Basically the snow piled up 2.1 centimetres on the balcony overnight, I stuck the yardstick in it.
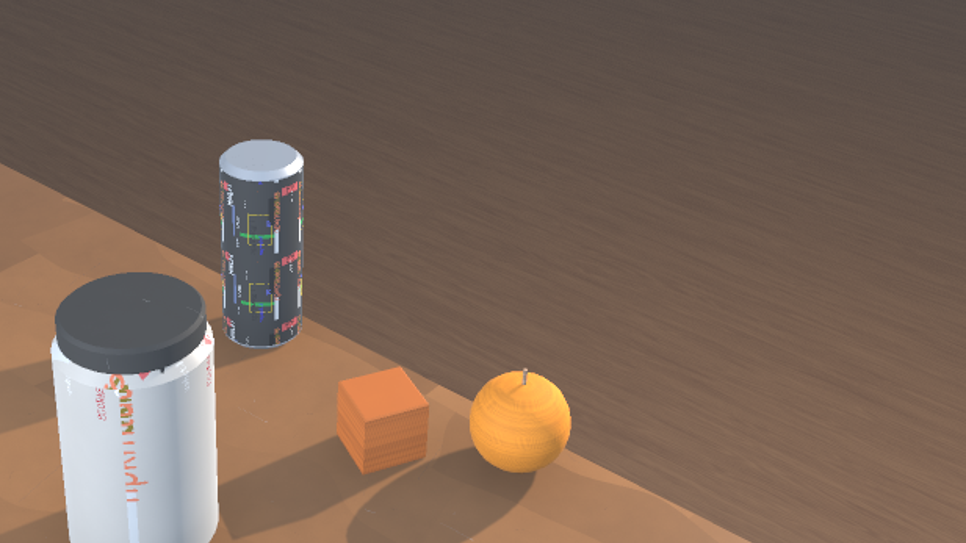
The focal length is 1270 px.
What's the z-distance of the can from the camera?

Its depth is about 80.6 centimetres.

